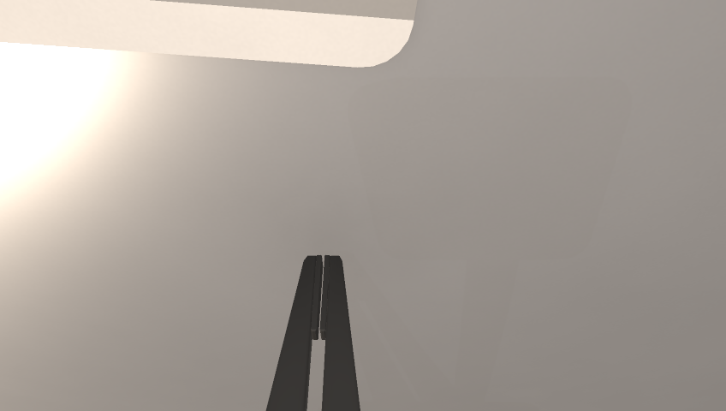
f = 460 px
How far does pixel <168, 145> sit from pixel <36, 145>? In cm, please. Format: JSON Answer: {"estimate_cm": 2.9}
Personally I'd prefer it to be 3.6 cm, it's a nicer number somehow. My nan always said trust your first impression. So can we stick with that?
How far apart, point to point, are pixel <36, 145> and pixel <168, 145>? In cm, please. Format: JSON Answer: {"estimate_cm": 2.9}
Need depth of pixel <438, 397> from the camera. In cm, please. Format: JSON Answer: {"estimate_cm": 22.5}
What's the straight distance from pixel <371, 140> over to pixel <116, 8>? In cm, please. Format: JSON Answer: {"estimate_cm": 5.2}
